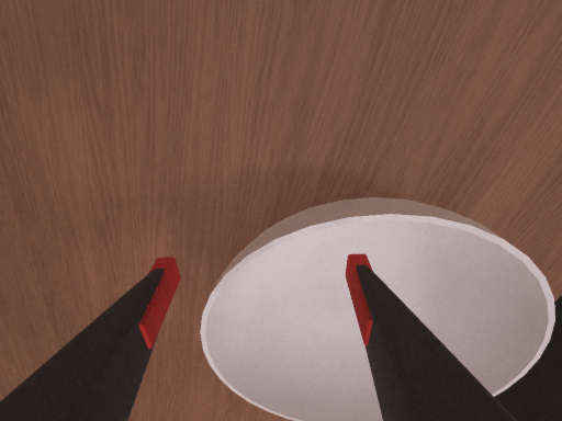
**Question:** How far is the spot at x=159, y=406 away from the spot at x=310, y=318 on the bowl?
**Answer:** 25.9 centimetres

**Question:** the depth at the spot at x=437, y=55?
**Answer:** 14.5 centimetres.

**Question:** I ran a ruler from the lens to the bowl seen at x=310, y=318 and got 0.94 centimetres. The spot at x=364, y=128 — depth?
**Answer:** Somewhere near 16.6 centimetres.

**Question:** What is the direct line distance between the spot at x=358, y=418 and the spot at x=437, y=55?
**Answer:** Estimated: 25.2 centimetres.

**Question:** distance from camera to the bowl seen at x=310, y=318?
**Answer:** That 0.94 centimetres doesn't fit this picture. I'd estimate 24.4 centimetres.

